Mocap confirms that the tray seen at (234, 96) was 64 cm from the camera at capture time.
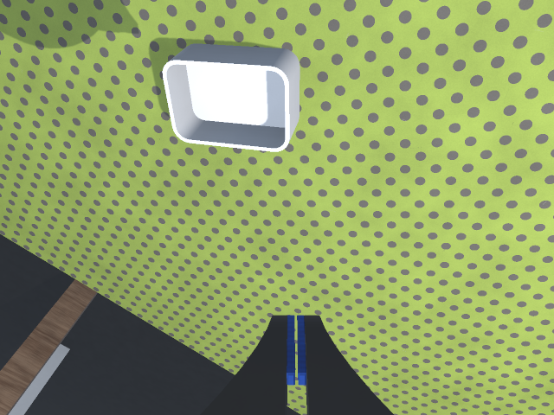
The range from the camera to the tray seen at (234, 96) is 64 cm.
